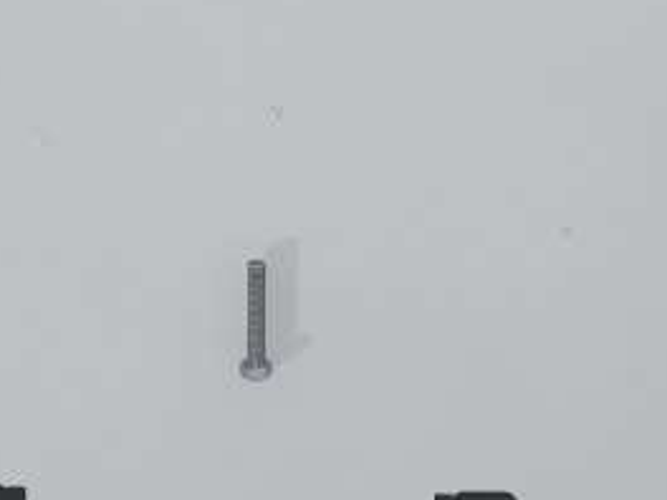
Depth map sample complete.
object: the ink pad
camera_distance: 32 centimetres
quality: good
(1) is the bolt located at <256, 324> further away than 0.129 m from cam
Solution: yes
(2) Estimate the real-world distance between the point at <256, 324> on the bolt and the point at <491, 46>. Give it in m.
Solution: 0.056
